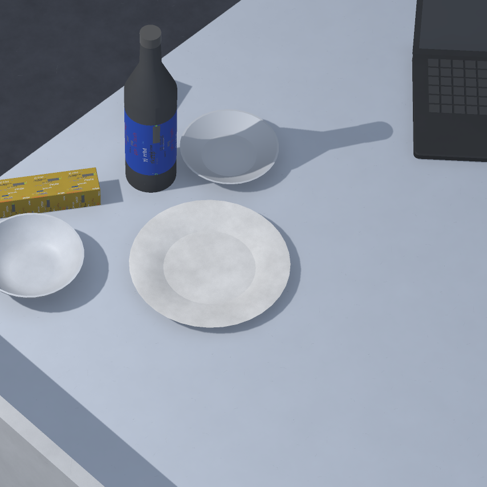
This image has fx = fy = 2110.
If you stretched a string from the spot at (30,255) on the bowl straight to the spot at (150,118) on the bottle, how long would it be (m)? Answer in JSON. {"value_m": 0.27}
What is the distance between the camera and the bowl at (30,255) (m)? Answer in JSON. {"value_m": 3.05}
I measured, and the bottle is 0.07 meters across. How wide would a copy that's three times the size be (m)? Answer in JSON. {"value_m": 0.21}
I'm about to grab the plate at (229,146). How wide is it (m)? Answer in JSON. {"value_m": 0.14}
